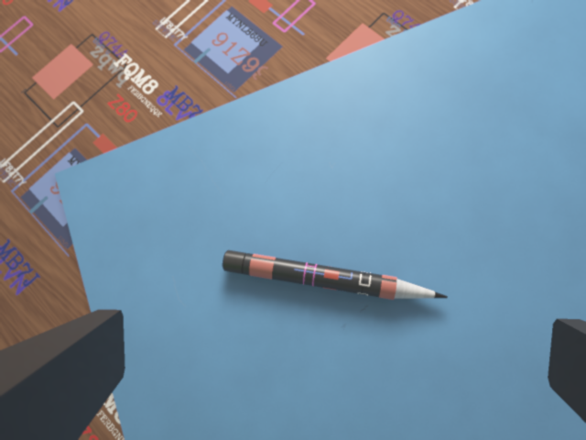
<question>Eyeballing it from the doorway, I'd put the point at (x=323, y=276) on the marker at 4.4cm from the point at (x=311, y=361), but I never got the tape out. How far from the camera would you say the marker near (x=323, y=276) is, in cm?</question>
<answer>26.6cm</answer>
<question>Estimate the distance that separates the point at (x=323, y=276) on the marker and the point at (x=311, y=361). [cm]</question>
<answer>5cm</answer>
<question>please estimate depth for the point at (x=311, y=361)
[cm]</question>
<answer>26.7cm</answer>
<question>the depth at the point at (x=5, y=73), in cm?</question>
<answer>34.3cm</answer>
